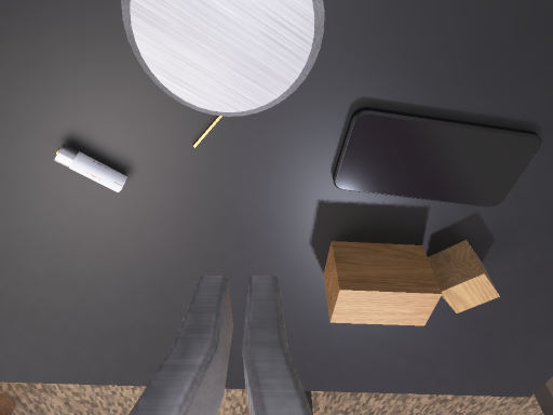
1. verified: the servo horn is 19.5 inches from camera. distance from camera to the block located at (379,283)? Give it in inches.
13.5 inches
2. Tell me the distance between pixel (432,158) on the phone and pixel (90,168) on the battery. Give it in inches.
10.1 inches
